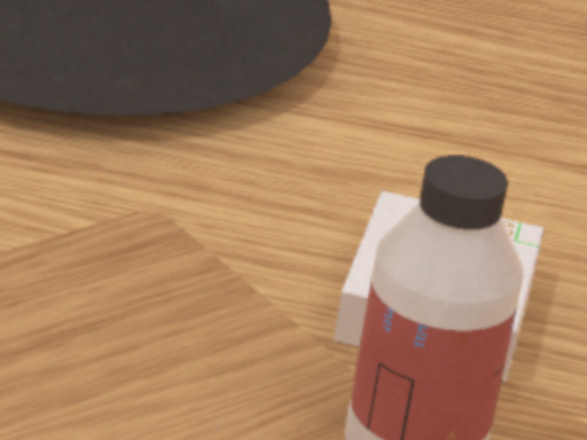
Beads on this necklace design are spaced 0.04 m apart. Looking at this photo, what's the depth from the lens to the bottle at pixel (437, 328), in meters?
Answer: 0.848 m
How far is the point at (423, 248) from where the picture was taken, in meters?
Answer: 0.844 m
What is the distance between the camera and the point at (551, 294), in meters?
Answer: 1.007 m
